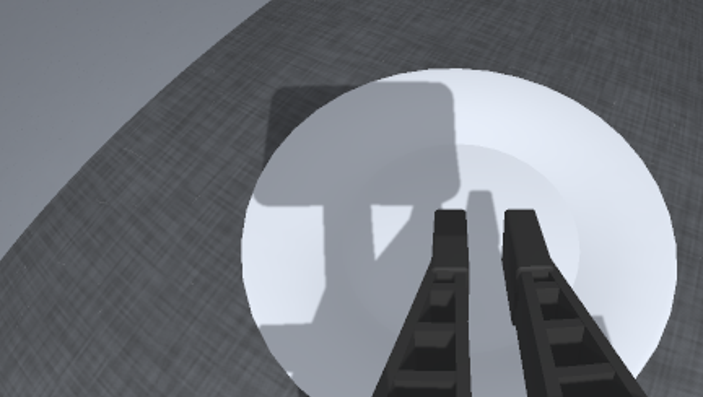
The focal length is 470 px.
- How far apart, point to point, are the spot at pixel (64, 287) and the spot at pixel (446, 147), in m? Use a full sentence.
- The straight-line distance between the spot at pixel (64, 287) and the spot at pixel (446, 147) is 0.192 m.
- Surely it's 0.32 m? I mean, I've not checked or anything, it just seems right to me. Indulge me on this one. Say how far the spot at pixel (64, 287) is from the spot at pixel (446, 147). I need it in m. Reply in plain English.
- Straight-line distance, the spot at pixel (64, 287) to the spot at pixel (446, 147): 0.192 m.
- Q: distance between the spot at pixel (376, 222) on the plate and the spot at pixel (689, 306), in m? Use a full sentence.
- A straight line from the spot at pixel (376, 222) on the plate to the spot at pixel (689, 306) would be 0.134 m long.
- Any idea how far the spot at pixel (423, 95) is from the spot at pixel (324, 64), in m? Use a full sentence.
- The Euclidean distance from the spot at pixel (423, 95) to the spot at pixel (324, 64) measures 0.069 m.
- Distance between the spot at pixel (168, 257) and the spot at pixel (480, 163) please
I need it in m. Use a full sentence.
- The distance from the spot at pixel (168, 257) to the spot at pixel (480, 163) is 0.144 m.
